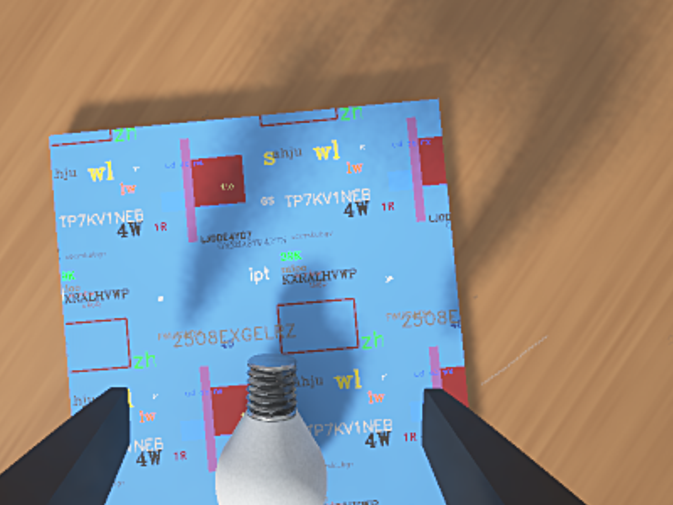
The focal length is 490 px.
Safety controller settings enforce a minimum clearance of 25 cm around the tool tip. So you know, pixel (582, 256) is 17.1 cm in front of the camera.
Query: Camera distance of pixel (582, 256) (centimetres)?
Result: The depth is 17.1 cm.
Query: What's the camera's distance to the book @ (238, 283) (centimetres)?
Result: The depth is 14.9 cm.
